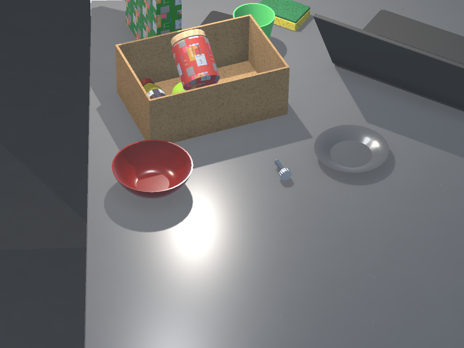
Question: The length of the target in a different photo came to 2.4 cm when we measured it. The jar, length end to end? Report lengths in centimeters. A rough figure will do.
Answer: 12 cm.

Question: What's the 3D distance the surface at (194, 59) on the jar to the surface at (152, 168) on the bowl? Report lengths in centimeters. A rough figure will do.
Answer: 24 cm.

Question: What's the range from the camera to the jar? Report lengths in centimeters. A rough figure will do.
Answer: 333 cm.

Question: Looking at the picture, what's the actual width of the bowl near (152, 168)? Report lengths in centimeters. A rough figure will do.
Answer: 15 cm.

